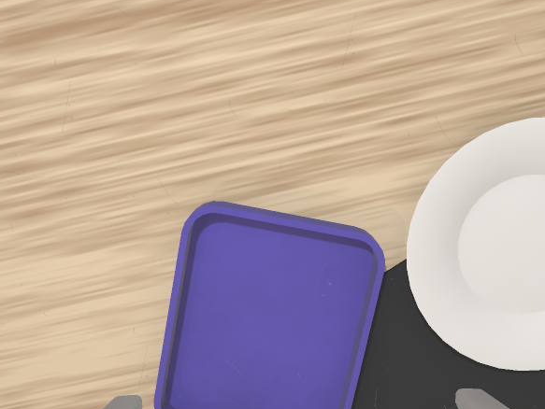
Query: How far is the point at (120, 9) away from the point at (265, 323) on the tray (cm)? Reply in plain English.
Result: I'd say 22.4 centimeters.
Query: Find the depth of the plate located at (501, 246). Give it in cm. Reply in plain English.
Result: About 34 centimeters from the camera.
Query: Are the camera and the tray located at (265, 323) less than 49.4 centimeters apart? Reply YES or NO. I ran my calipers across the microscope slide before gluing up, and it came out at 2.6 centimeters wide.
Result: YES
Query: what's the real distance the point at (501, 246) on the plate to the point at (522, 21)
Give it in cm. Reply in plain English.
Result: Around 14.5 centimeters.
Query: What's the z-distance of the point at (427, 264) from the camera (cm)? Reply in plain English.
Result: It's 33.4 centimeters away.
